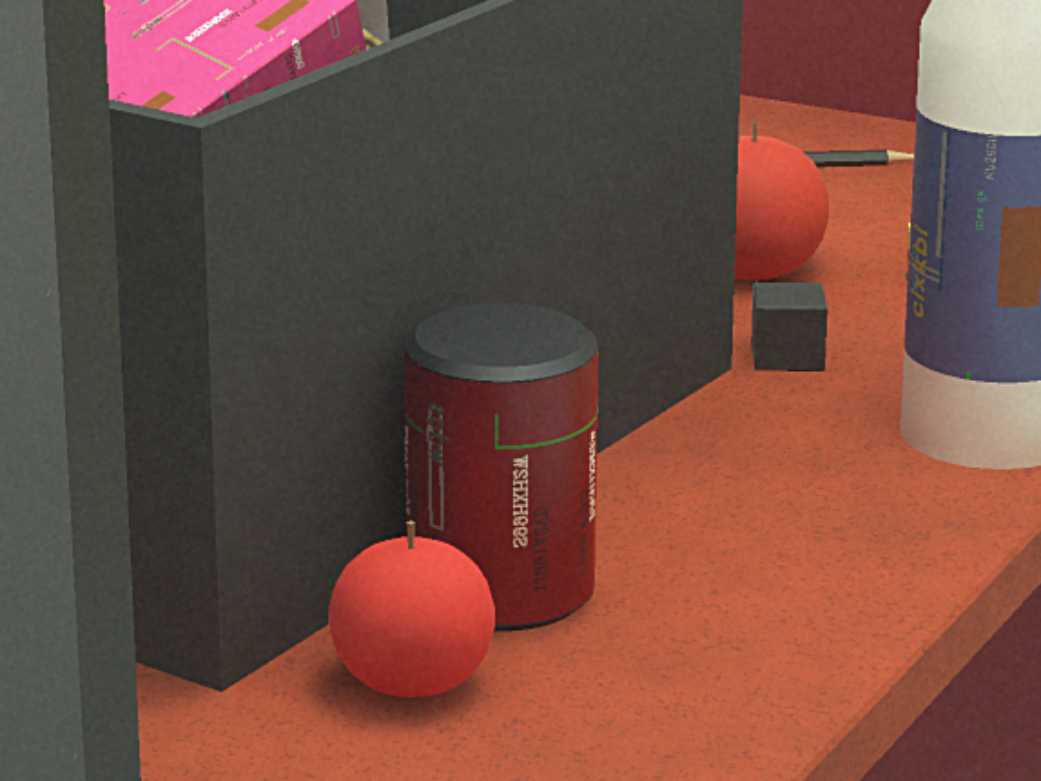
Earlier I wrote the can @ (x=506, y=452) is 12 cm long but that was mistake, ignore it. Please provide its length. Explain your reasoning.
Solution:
Depth ≈ 117.0 cm
Endpoints: (501, 303), (501, 629)
Size in the image = 629 - 303 = 326 px
Focal length ≈ 3040 px
Physical size = depth · size in the image / focal length = 117.0 · 326 / 3040 = 12.5 cm
